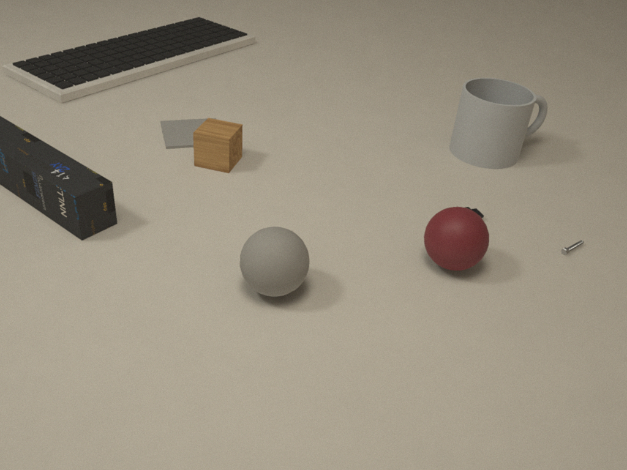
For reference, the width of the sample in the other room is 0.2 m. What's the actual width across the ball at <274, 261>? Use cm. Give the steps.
Depth: about 49.6 cm
Endpoints: (240, 261), (309, 261)
Apparent size = 309 - 240 = 69 px
Focal length: about 630 px
Actual size = depth * apparent size / focal length = 49.6 * 69 / 630 = 5.4 cm
